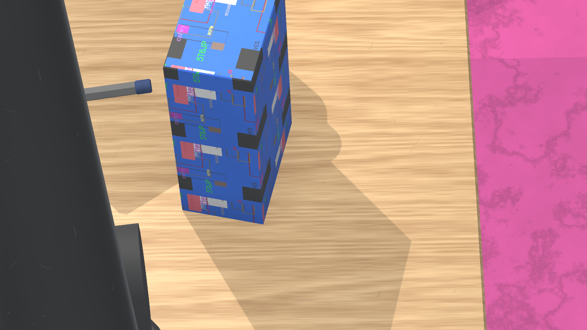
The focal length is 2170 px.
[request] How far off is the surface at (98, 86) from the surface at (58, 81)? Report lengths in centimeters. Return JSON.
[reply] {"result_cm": 68.3}
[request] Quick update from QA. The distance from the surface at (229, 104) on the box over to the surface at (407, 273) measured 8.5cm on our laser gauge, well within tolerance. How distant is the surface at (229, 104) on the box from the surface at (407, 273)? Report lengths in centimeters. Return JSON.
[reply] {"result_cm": 8.5}
